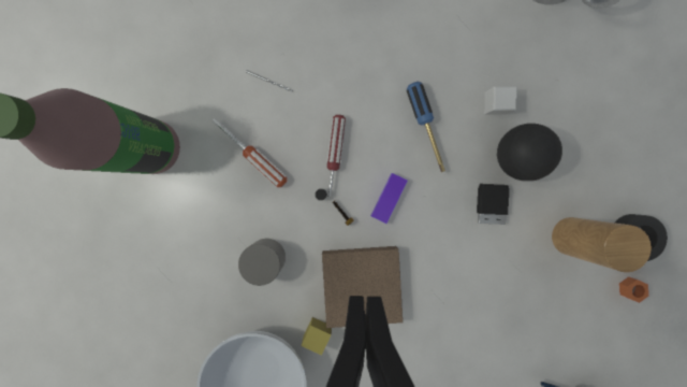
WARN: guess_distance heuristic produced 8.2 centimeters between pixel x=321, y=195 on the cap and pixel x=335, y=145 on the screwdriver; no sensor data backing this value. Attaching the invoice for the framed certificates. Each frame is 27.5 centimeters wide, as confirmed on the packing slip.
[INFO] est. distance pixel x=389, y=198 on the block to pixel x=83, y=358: 42.9 centimeters
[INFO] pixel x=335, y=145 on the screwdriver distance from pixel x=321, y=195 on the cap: 6.1 centimeters
